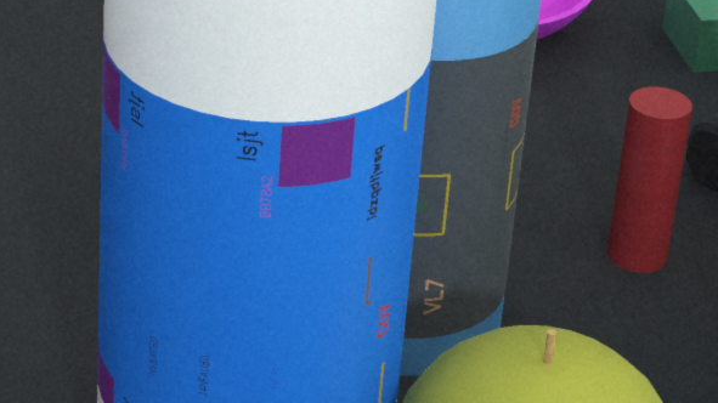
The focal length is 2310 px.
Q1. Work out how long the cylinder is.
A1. around 2.6 inches

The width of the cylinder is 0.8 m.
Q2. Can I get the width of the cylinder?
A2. That 0.8 m doesn't fit this picture. I'd estimate 0.8 inches.

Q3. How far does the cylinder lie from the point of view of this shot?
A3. It's roughly 30.8 inches from the lens.

